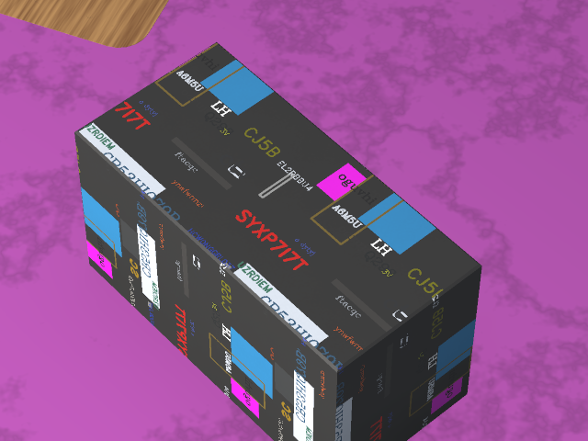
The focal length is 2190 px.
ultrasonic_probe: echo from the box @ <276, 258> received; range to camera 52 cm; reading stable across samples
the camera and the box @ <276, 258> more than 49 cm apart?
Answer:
yes
